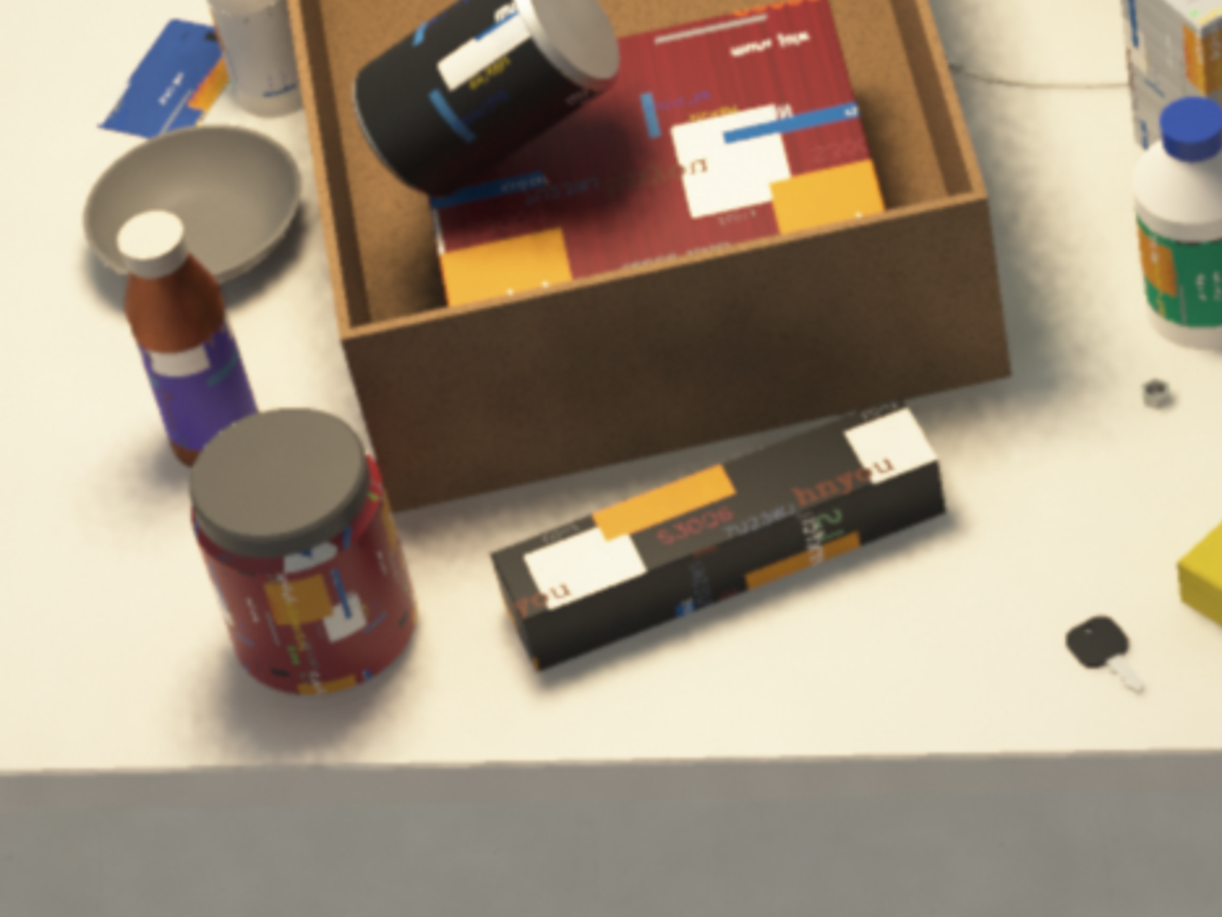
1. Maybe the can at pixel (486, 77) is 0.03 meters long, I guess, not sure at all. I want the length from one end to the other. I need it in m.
Around 0.13 meters long.
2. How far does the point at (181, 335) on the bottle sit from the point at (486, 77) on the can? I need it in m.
Close to 0.19 meters.
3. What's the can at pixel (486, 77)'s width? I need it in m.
Looks like 0.07 meters.
